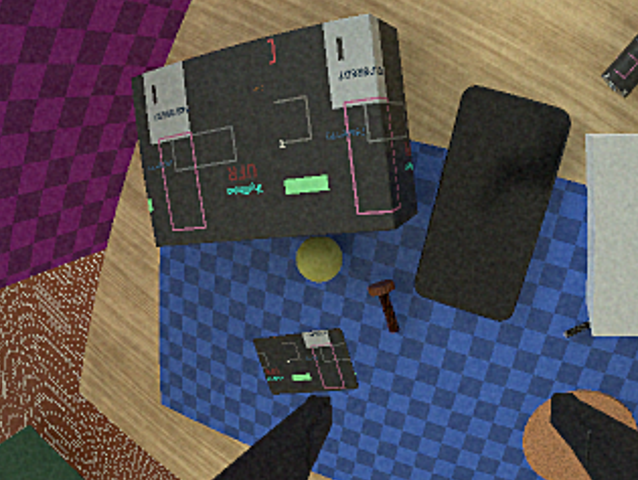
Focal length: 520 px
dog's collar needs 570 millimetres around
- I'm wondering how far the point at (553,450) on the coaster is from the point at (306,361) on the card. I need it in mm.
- The 3D distance between the point at (306,361) on the card and the point at (553,450) on the coaster comes to 211 millimetres.
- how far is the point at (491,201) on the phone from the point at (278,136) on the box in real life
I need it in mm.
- Measured in 3D, the distance from the point at (278,136) on the box to the point at (491,201) on the phone is 142 millimetres.
